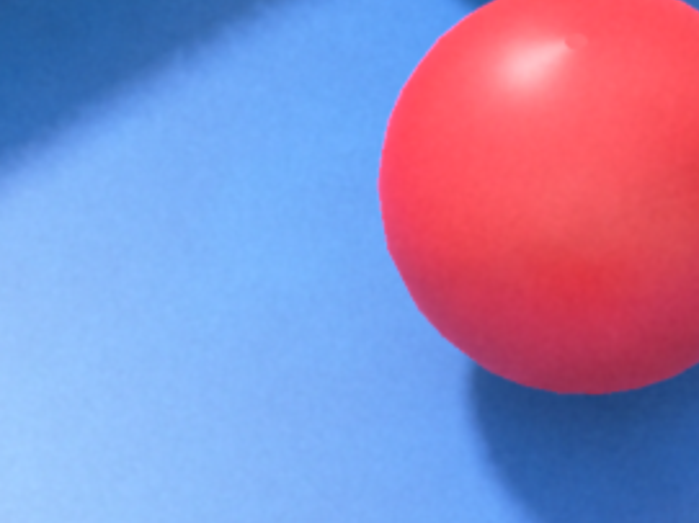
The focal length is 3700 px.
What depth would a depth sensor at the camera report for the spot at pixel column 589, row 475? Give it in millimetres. 598mm
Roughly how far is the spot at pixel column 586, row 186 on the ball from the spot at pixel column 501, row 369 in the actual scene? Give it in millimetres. 40mm
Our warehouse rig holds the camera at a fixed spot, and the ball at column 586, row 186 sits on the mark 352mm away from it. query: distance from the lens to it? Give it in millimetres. 352mm
